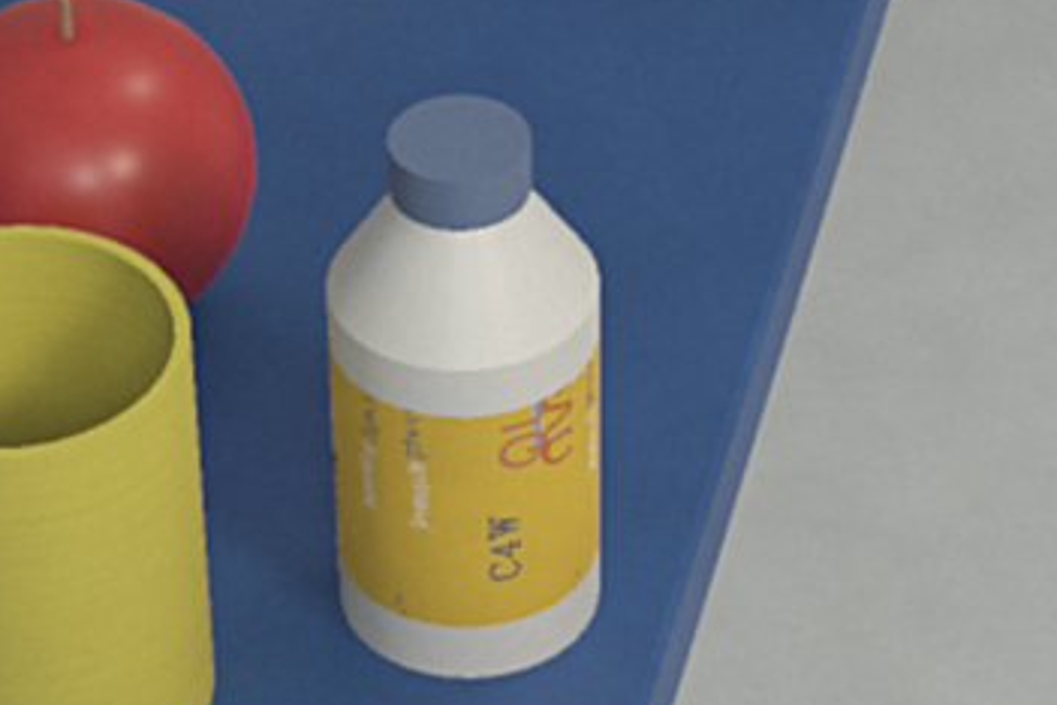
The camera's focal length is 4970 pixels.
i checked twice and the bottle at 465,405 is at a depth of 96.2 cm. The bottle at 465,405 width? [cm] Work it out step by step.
Depth = 96.2 cm (from the question)
Opposite edges: (332, 387), (597, 387)
Size in the image = 597 − 332 = 265 px
Real size = depth × size in the image / focal length = 96.2 × 265 / 4970 = 5.1 cm
